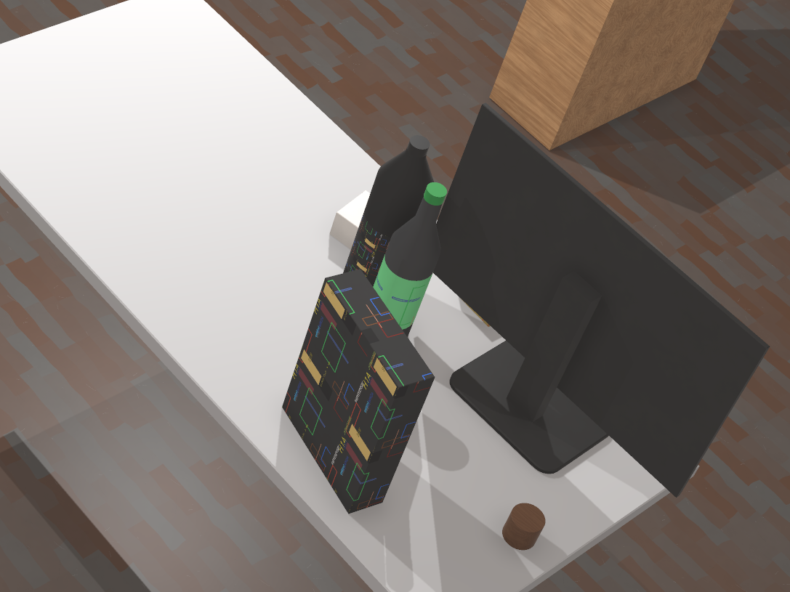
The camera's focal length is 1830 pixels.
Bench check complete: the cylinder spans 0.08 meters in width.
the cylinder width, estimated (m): 0.08
